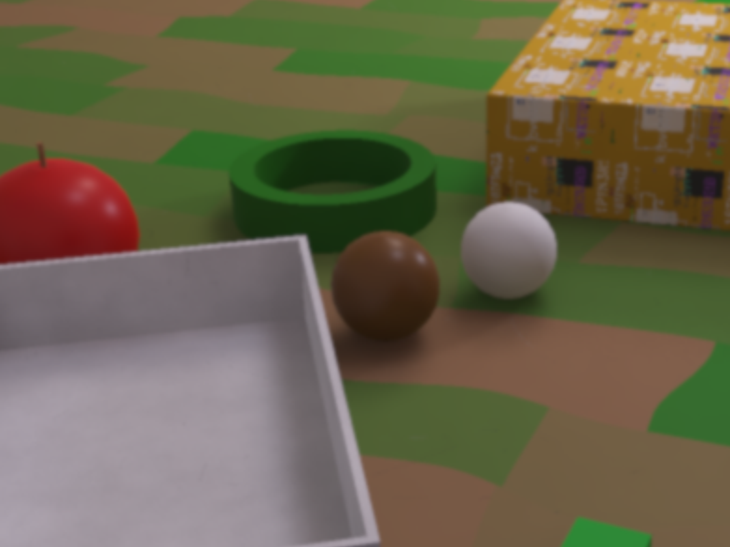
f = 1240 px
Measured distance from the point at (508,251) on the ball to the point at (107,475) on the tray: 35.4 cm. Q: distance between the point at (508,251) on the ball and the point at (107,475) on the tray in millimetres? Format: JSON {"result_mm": 354}
